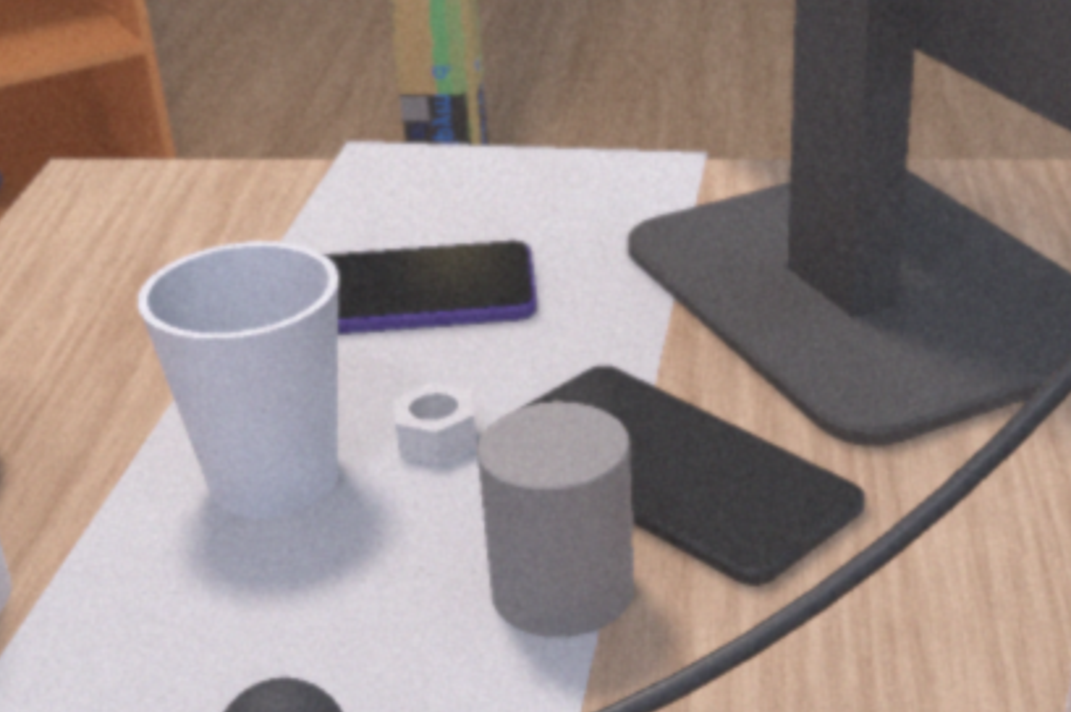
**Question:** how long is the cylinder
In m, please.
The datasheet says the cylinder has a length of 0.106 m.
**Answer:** 0.106 m end to end.

